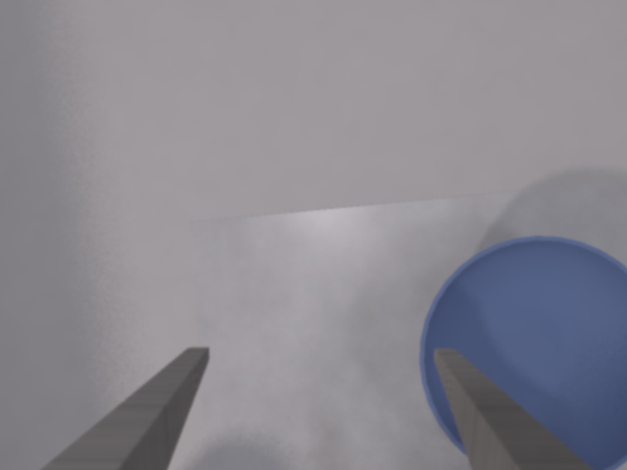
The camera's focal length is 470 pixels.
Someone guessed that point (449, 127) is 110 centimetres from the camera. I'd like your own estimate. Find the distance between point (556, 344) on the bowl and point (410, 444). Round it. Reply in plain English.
About 13 centimetres apart.
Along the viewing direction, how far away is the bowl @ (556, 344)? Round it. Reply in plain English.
It's roughly 33 centimetres from the lens.
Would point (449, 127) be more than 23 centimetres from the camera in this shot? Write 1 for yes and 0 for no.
1
